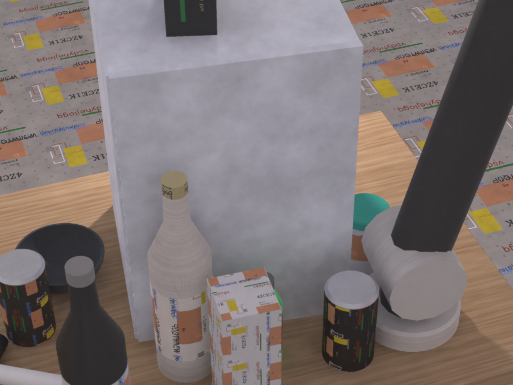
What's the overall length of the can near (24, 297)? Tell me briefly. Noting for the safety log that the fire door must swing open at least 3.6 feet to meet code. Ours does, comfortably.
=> Looks like 0.4 feet.
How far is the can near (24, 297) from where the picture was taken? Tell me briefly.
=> Roughly 4.8 feet.
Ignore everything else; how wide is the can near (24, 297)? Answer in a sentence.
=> I'd say 0.2 feet.
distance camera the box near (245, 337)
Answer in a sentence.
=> It's roughly 4.3 feet from the lens.
